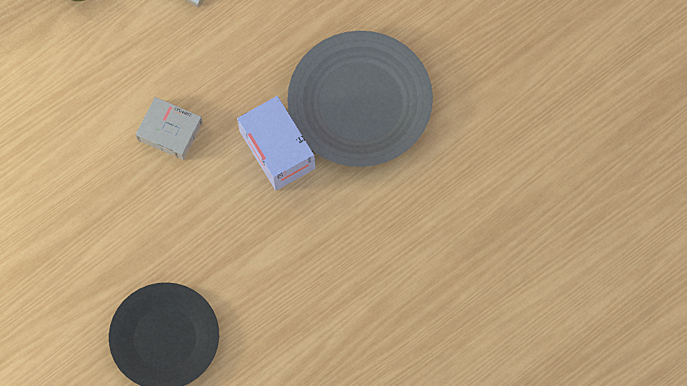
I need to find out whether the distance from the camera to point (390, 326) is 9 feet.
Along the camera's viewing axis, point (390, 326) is 11.4 feet out.
